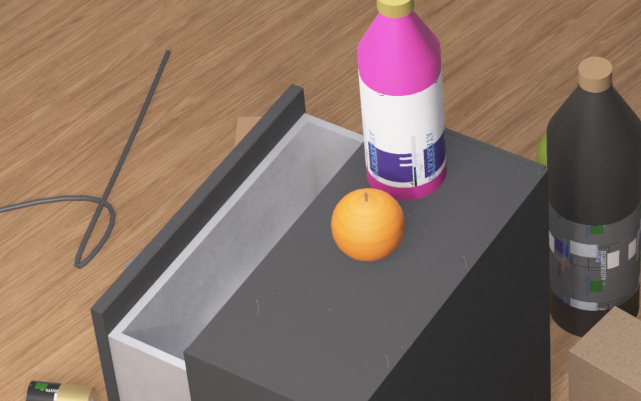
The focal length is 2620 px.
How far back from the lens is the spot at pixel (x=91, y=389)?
Approximately 2.48 meters
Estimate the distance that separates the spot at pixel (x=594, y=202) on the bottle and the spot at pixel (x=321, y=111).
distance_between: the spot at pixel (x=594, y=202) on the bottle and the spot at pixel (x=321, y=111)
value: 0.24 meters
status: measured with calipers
0.24 meters
